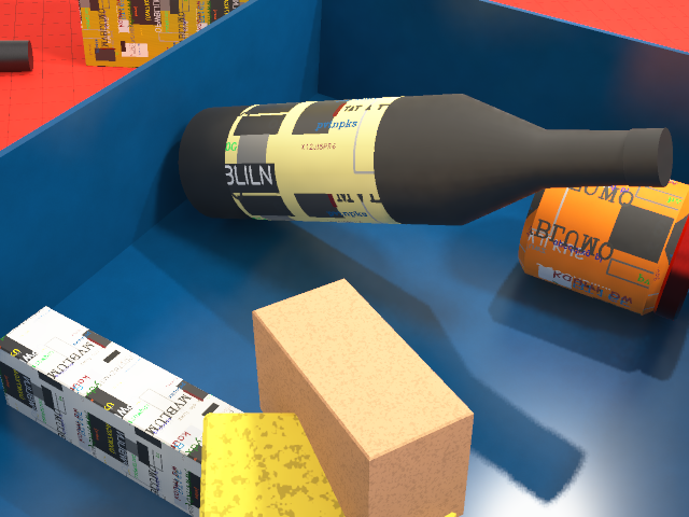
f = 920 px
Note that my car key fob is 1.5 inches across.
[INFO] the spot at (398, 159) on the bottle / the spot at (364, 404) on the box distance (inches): 7.6
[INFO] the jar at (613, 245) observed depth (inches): 21.5
